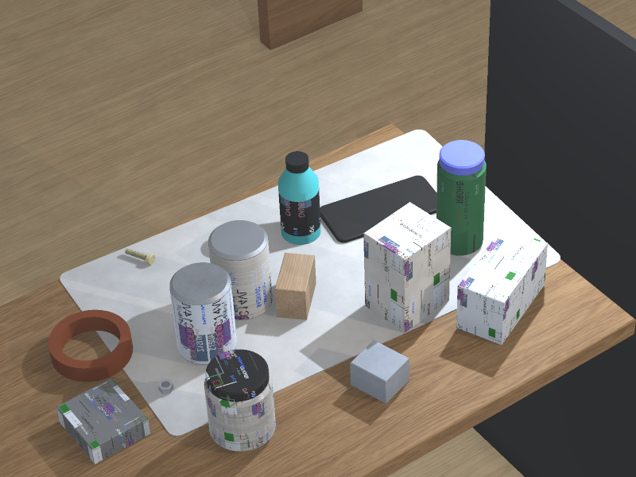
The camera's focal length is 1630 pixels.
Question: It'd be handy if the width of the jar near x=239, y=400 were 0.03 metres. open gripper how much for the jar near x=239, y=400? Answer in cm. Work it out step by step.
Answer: Depth ~ 185.6 cm
Edge pixels: (206, 403), (273, 397)
Apparent size = sqrt((273 - 206)**2 + (403 - 397)**2) = 67 px
Real size = depth * apparent size / focal length = 185.6 * 67 / 1630 = 7.6 cm
